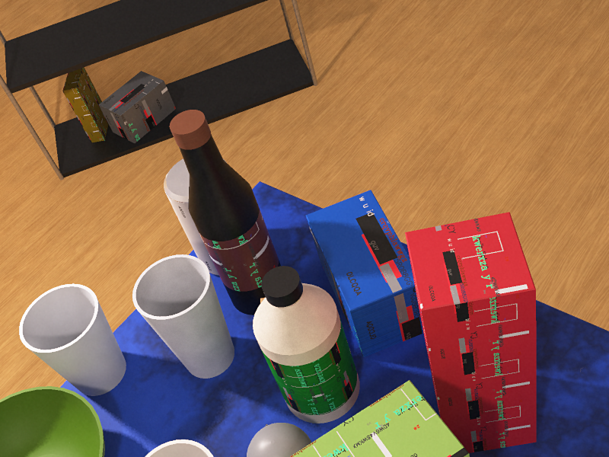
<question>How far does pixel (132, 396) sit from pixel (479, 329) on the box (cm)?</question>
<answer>38.1 cm.</answer>
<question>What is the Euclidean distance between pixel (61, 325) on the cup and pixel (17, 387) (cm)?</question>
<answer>89.6 cm.</answer>
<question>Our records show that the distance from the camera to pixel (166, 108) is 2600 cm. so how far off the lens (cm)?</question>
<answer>I think there's been a mix-up: it looks like 201.4 cm, not 2600 cm.</answer>
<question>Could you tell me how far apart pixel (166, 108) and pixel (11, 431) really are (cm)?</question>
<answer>136.7 cm.</answer>
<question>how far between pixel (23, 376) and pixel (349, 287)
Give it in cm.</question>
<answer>109.6 cm.</answer>
